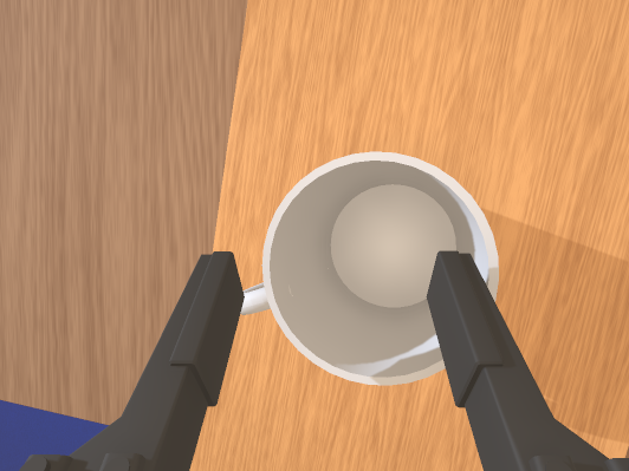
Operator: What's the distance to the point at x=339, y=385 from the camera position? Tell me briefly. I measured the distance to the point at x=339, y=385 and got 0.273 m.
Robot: Depth: 0.273 m.
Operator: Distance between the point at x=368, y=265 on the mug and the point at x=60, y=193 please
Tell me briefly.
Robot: 0.3 m
